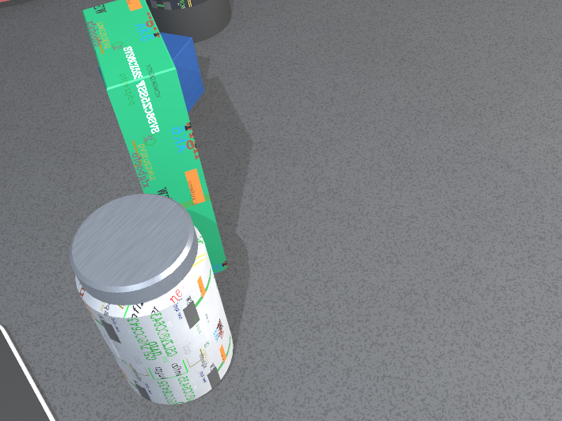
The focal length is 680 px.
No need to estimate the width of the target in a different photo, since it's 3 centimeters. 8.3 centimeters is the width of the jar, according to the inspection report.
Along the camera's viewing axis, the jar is 41.7 centimeters out.
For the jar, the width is 8.3 centimeters.
